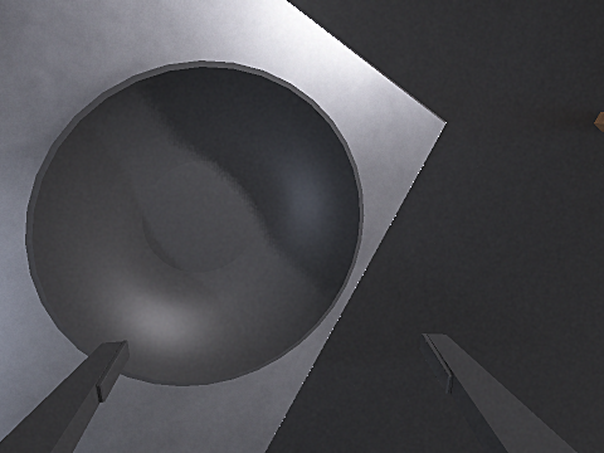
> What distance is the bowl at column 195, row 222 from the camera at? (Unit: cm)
roughly 27.9 centimetres
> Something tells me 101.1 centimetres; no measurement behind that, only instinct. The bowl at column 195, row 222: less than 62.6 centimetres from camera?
yes
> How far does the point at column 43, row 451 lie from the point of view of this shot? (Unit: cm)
roughly 9 centimetres
